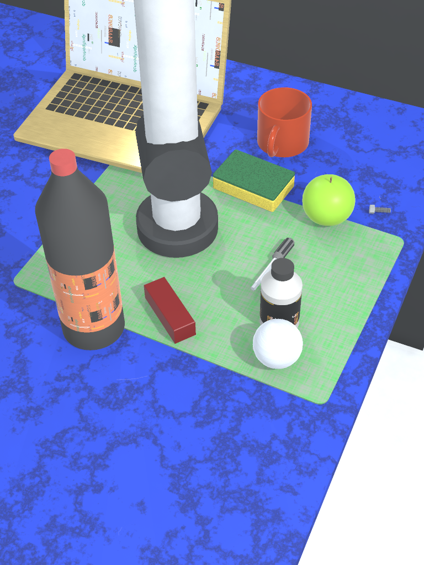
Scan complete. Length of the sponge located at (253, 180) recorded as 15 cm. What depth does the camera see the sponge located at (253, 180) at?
182 cm from the camera.

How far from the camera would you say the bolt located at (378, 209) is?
The depth is 180 cm.

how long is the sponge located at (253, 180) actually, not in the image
It's 15 cm long.

